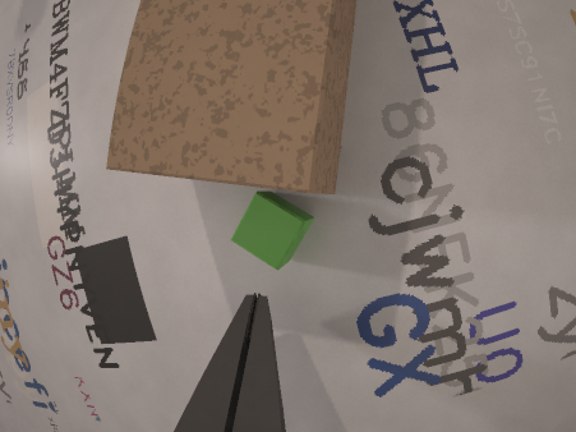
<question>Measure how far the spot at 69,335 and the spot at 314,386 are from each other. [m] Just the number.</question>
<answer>0.147</answer>
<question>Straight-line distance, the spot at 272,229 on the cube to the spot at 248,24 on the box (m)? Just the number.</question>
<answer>0.068</answer>
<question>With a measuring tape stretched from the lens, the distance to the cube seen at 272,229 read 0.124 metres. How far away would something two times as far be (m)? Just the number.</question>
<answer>0.248</answer>
